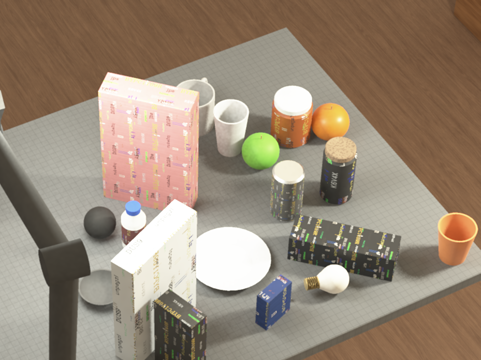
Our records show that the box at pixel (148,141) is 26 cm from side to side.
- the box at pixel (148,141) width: 26 cm
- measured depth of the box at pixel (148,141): 419 cm
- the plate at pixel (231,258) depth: 426 cm
